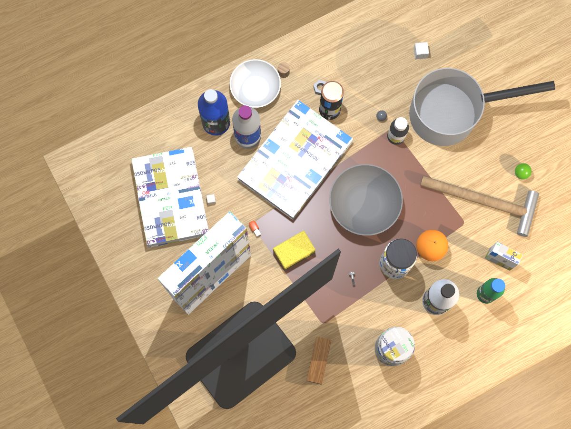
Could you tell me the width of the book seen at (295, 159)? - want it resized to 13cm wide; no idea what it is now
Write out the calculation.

Distance from the camera ≈ 227.5 cm
Opposite edges: (268, 138), (323, 180)
Size in pixels = √((323 - 268)² + (180 - 138)²) = 69 px
Focal length ≈ 940 px
Physical size = distance from the camera × size in pixels / focal length = 227.5 × 69 / 940 = 16.7 cm
